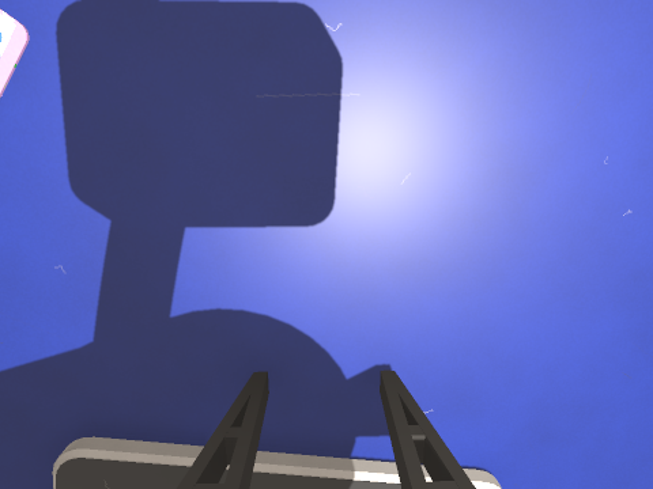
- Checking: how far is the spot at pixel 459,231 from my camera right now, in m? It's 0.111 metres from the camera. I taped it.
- 0.111 metres
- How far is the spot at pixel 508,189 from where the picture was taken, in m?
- 0.108 metres
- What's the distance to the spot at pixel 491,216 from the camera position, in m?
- 0.11 metres
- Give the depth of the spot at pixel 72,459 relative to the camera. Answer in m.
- 0.116 metres
